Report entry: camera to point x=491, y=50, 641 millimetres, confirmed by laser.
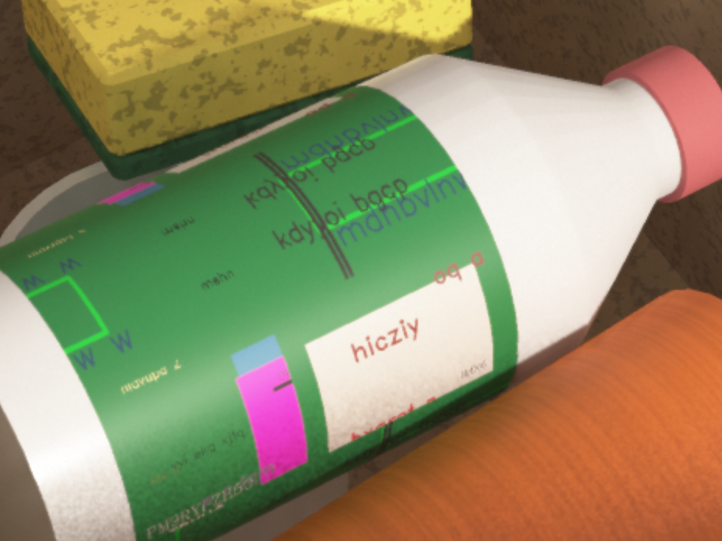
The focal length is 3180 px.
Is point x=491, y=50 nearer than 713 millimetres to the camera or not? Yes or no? yes
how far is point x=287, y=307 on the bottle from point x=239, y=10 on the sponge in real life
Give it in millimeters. 88
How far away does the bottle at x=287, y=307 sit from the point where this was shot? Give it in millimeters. 442
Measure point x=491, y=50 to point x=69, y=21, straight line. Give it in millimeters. 145
